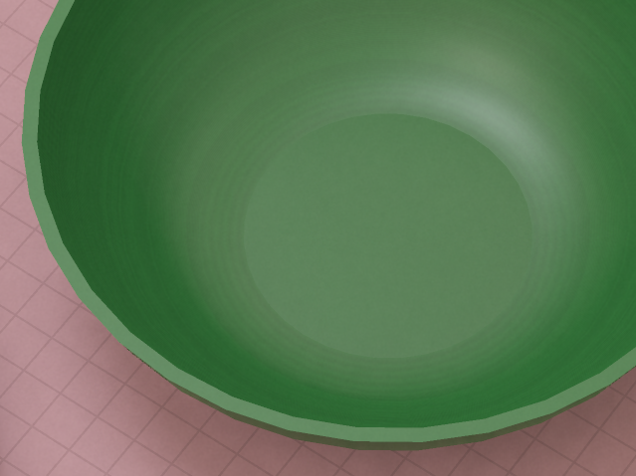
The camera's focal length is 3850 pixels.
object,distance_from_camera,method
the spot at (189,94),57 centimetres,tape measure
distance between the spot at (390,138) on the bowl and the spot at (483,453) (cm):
5
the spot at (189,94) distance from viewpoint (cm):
57
